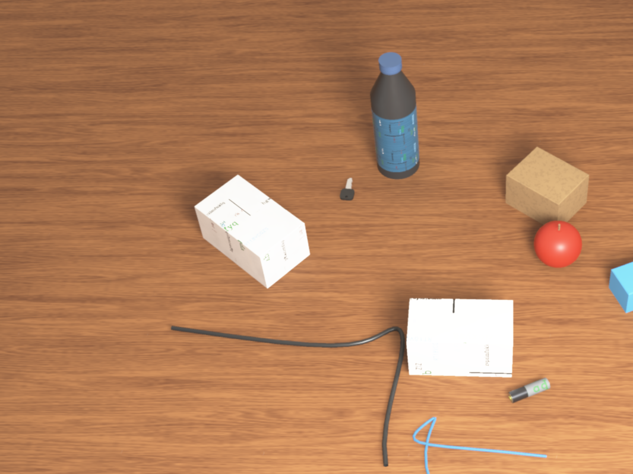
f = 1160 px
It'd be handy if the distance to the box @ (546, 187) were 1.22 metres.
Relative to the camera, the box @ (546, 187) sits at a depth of 1.54 metres.
